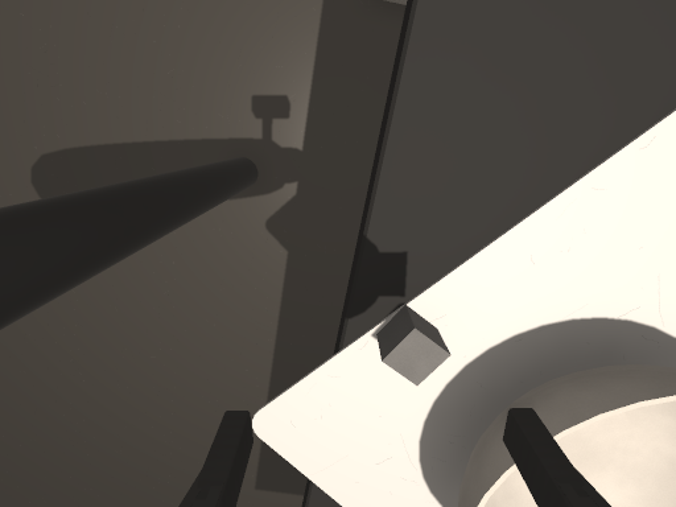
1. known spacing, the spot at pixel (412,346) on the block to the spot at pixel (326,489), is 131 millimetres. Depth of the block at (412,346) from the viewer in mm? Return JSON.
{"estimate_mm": 154}
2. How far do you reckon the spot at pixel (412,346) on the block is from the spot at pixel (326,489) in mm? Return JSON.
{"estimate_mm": 131}
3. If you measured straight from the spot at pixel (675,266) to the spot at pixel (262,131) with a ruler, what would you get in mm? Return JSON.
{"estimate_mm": 798}
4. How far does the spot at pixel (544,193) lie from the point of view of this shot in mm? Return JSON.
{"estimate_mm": 156}
